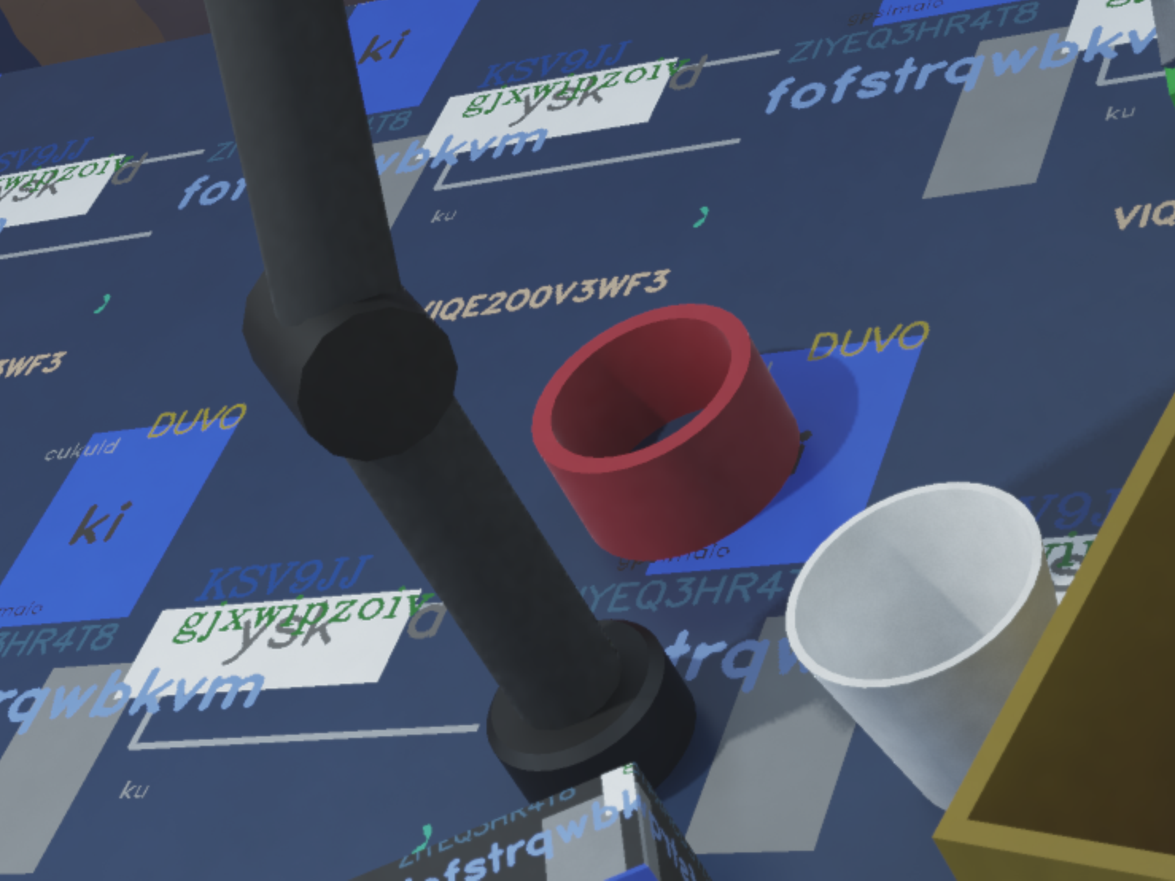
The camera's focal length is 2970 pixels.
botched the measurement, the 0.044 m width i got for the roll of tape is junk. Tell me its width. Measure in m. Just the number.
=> 0.089
